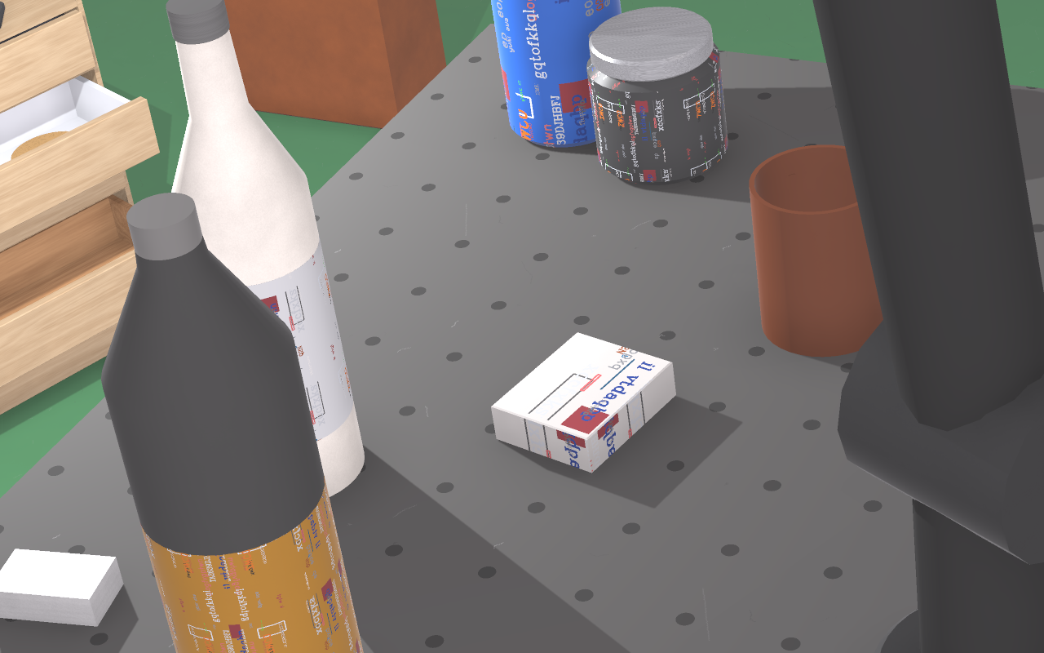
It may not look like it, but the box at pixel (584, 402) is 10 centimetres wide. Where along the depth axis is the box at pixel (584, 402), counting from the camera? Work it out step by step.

Actual size: about 10.0 cm (from the question)
Opposite edges: (530, 450), (637, 351)
Size in the image = sqrt((637 - 530)^2 + (450 - 351)^2) = 146 px
Focal length: about 2390 px
Distance = focal length * actual size / size in the image = 2390 * 10.0 / 146 = 163.7 cm
